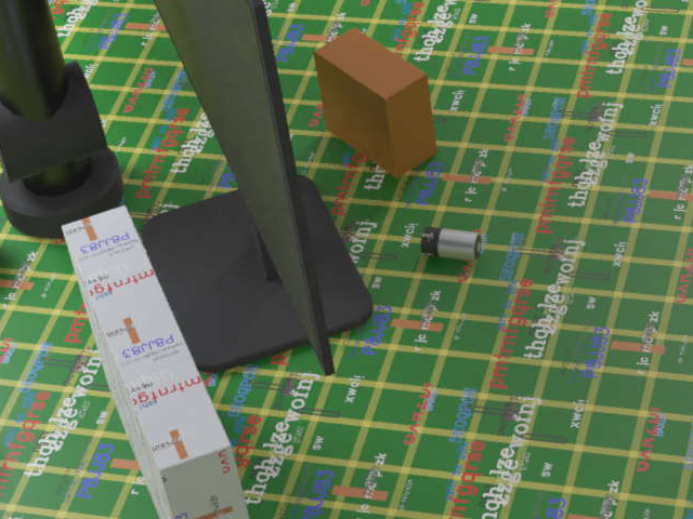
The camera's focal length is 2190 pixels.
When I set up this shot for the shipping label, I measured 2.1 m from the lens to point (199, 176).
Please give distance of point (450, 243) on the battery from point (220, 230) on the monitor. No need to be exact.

0.2 m

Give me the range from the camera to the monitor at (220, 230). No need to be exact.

2 m

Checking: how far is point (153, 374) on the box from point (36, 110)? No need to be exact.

0.4 m

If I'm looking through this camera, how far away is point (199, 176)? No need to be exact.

2.1 m

